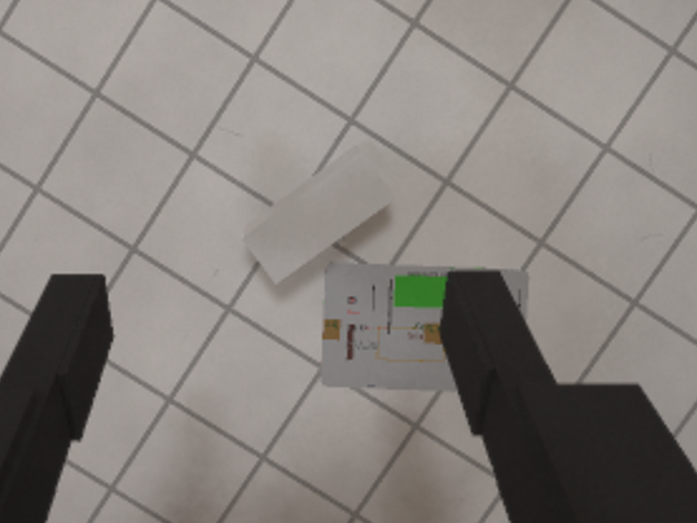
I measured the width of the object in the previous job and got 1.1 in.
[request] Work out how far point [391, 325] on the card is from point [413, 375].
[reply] My estimate is 1 in.
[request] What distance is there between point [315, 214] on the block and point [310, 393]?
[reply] It's about 3.4 in.
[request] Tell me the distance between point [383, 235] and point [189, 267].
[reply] approx 3.3 in
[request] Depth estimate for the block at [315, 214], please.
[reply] It's 9.5 in away.
